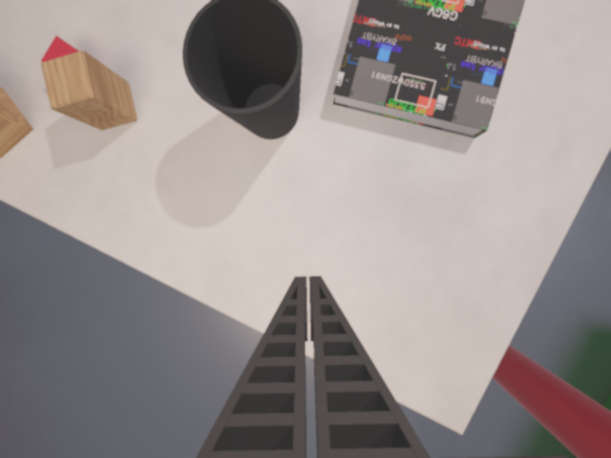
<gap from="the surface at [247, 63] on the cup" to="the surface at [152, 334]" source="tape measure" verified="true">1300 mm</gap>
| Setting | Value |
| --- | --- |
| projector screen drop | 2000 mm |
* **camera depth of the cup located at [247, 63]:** 234 mm
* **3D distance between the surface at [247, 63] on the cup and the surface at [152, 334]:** 1300 mm
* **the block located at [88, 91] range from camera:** 226 mm
